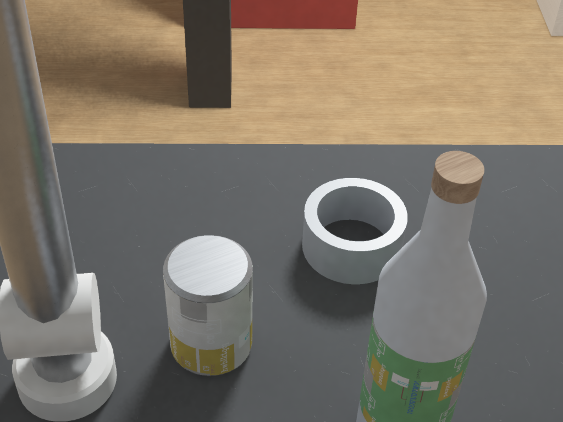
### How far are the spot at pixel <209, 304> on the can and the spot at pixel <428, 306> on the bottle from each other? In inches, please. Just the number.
7.8

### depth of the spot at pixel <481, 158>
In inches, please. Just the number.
39.9

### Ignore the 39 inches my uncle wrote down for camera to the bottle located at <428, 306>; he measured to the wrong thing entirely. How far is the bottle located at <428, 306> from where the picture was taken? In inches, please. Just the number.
23.7

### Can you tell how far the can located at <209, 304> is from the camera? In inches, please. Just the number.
28.5

